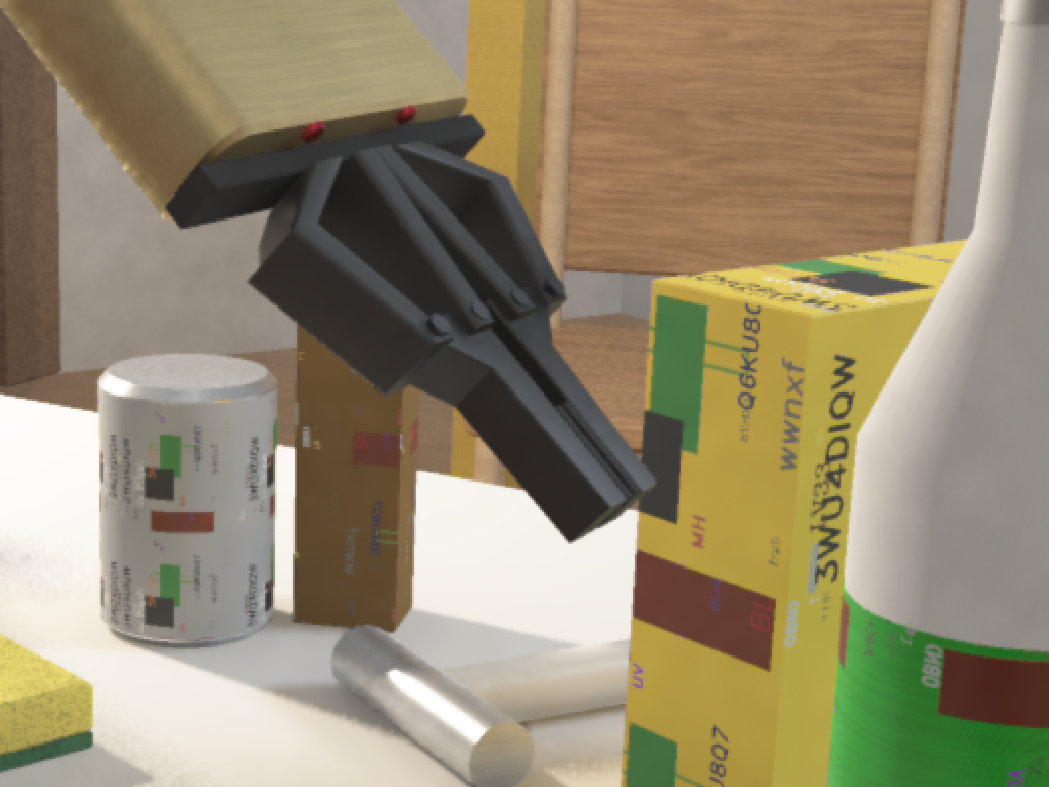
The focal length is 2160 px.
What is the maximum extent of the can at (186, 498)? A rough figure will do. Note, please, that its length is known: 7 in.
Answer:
7 in.
